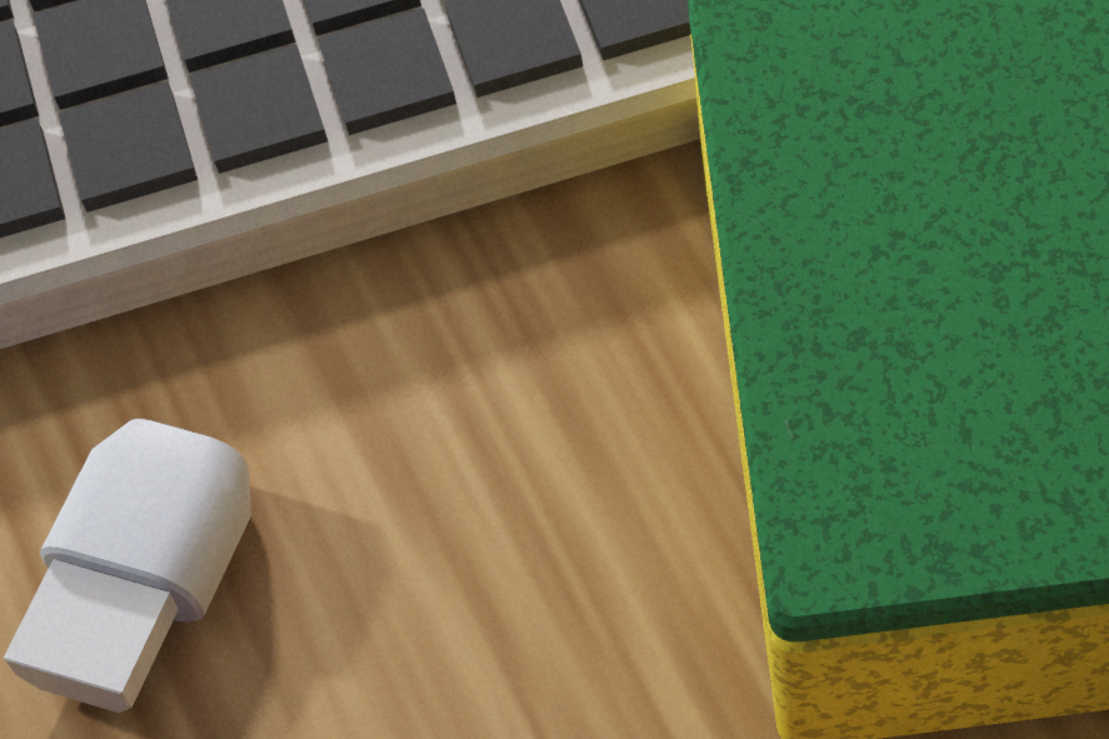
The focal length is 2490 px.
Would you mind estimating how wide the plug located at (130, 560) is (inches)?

0.9 inches.

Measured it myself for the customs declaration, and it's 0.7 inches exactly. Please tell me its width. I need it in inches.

0.7 inches.

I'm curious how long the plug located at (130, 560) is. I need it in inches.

1.2 inches.

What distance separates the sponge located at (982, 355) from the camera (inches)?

9.3 inches.

